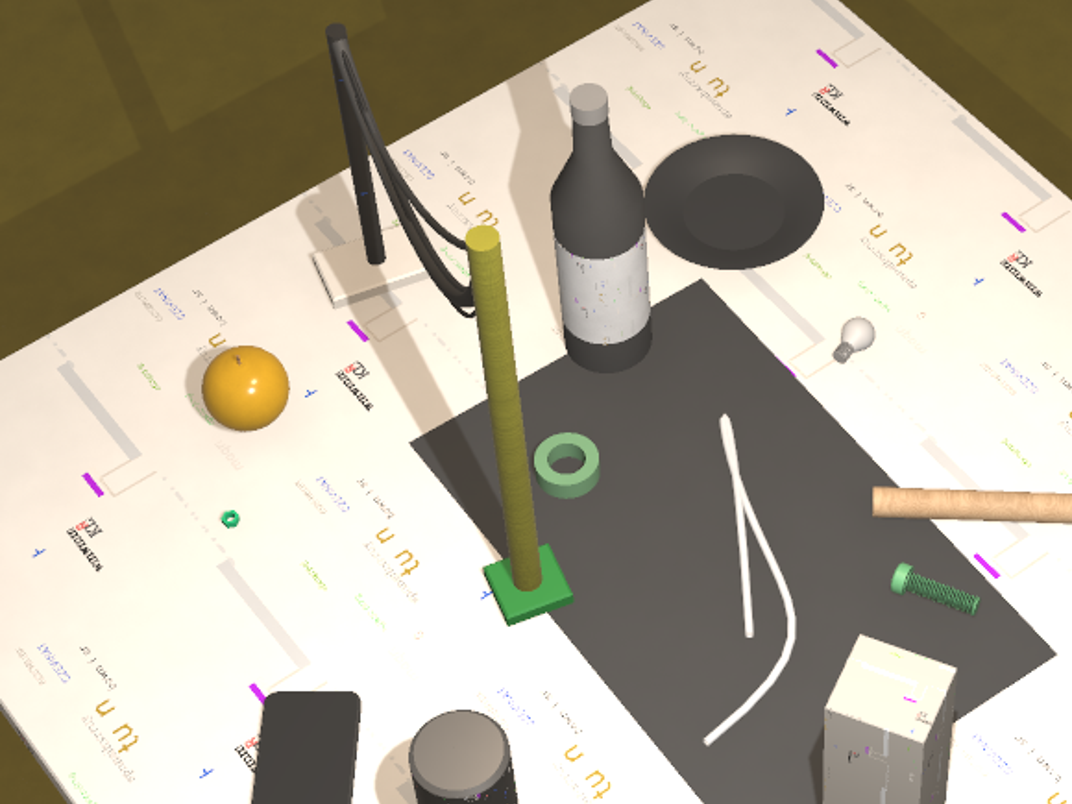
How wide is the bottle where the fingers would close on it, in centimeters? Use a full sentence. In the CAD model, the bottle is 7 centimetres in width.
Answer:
Width-wise, the bottle comes in at 7 centimetres.
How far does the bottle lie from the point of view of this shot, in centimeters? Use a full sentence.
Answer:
The range from the camera to the bottle is 214 centimetres.
